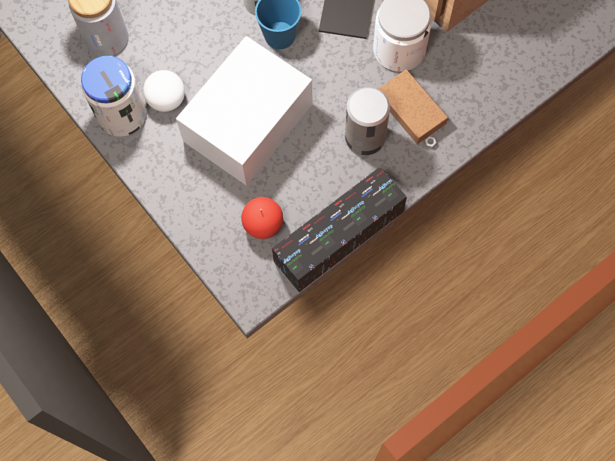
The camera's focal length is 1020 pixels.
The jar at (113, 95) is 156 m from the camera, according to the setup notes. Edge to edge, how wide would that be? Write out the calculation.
156 m can't be right, so I'll go by the picture.
Distance ≈ 156.2 cm
Endpoints: (91, 107), (136, 84)
Apparent span = √((136 - 91)² + (107 - 84)²) = 51 px
Physical span = distance · apparent span / focal length = 156.2 · 51 / 1020 = 7.8 cm
